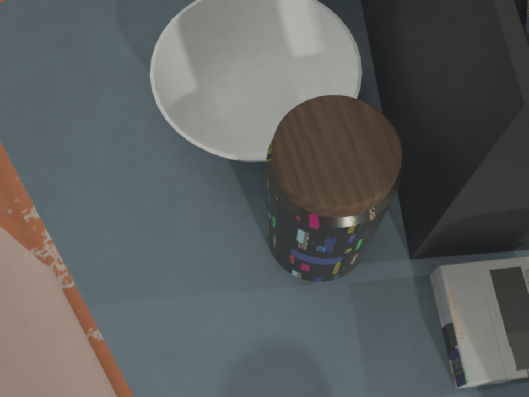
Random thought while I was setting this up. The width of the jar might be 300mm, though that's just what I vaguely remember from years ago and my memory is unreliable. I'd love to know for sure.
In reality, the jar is 77mm wide.
